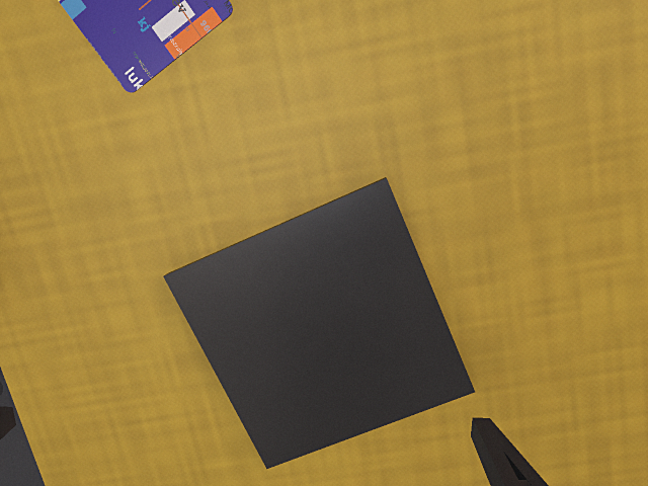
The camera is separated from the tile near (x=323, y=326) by 19cm.
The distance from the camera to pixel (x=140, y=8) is 16.9cm.
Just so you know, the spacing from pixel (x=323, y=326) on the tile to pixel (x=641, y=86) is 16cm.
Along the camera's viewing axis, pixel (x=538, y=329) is 19.5cm out.
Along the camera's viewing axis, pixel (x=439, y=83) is 17.5cm out.
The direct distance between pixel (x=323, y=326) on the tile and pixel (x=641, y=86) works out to 16cm.
